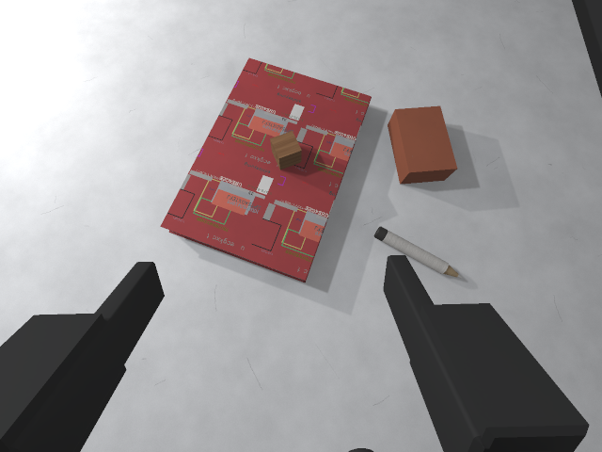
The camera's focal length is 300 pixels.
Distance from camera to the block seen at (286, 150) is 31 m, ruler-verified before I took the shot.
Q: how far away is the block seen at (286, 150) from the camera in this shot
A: Roughly 30.9cm. The 31 m figure must have the wrong number or unit.
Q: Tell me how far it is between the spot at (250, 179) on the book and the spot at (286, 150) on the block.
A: 5.1cm
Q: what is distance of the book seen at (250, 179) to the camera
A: 32.6cm
